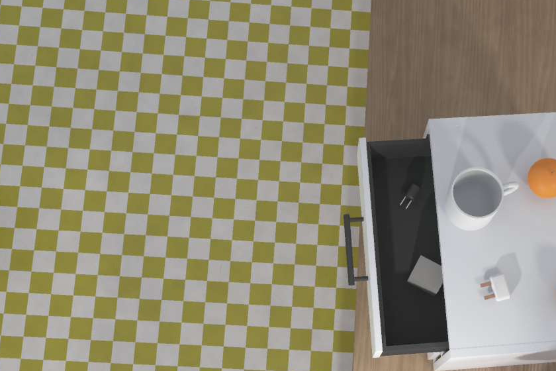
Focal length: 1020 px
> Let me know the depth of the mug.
1.77 m
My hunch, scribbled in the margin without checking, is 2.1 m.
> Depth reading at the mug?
1.77 m
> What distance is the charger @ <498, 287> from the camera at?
1.73 m
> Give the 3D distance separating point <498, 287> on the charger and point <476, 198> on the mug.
0.16 m
